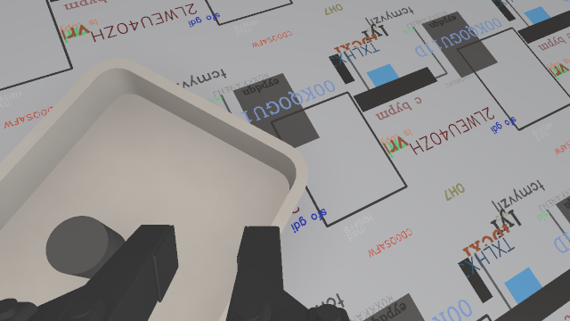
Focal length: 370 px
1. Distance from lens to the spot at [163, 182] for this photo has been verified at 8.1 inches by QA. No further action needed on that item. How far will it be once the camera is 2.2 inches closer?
5.9 inches
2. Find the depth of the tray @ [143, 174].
Approx. 8.1 inches
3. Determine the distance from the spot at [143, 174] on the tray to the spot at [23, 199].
Approx. 2.4 inches
